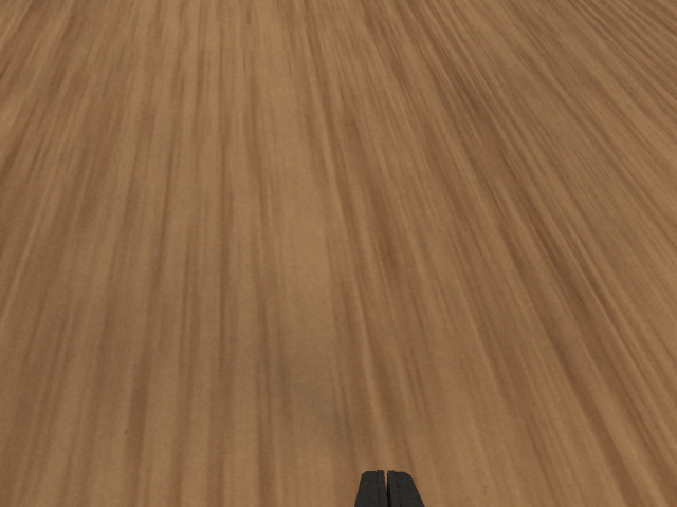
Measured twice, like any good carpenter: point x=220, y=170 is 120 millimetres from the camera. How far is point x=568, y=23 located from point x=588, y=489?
I get 235 millimetres.
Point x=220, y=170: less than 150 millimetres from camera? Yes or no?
Yes.
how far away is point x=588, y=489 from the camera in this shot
That's 85 millimetres.
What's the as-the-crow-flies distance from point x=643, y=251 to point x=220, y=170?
I get 134 millimetres.
